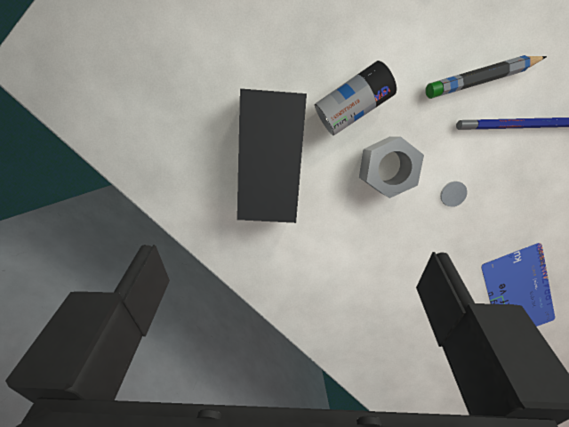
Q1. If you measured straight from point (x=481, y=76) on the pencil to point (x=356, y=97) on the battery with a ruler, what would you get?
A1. About 3.7 in.

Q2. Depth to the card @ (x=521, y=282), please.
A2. Depth: 10.2 in.

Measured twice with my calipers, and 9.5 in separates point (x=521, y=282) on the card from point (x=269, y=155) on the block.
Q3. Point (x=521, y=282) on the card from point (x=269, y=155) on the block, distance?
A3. No need to estimate: it's 9.5 in.

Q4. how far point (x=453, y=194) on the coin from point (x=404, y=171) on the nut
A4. It comes to 1.9 in.

